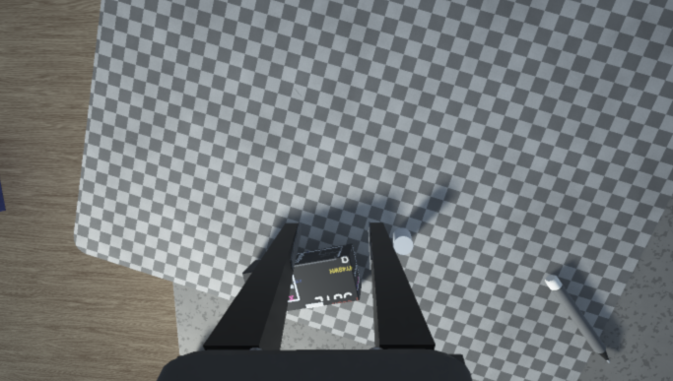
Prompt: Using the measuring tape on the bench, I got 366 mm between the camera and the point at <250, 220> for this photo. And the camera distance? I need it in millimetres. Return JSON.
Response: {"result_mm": 366}

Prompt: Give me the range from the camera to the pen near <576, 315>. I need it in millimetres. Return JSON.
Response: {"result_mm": 315}

